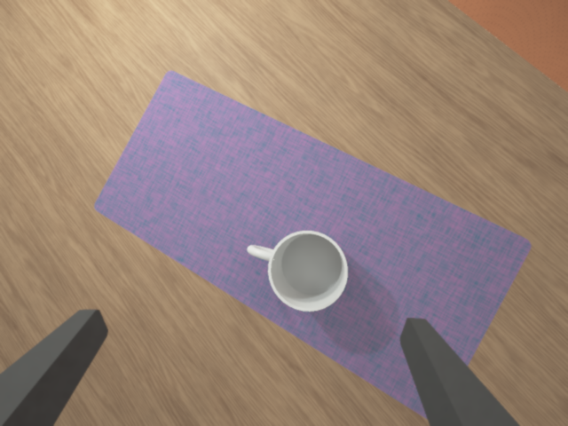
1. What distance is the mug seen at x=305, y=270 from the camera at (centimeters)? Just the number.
38
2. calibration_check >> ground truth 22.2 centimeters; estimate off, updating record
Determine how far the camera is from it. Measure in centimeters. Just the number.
22.2
